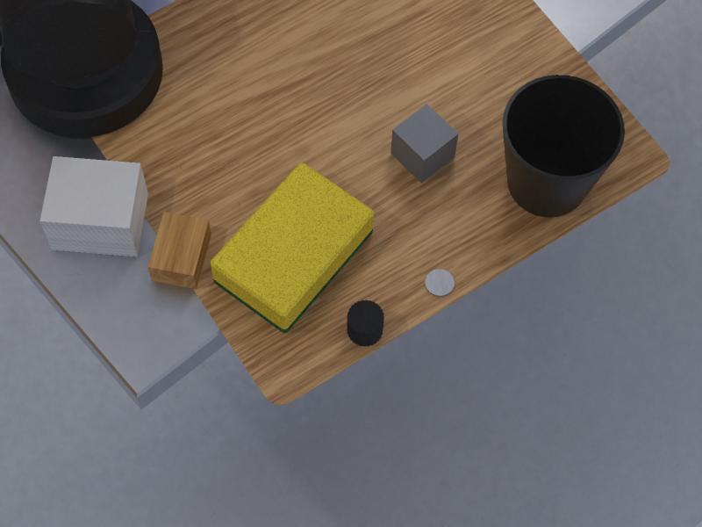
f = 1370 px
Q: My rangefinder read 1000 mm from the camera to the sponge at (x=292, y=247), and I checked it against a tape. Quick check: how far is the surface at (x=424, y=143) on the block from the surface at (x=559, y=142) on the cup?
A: Around 110 mm.
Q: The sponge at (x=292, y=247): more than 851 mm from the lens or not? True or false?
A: True.
